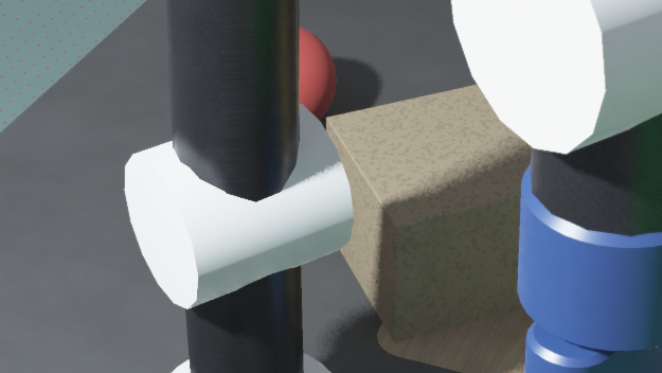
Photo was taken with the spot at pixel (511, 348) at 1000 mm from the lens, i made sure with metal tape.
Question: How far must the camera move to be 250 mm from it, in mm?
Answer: 750 mm

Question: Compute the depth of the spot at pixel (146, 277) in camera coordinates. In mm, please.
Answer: 1052 mm

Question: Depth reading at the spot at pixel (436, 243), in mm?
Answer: 971 mm

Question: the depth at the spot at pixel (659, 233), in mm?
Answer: 536 mm

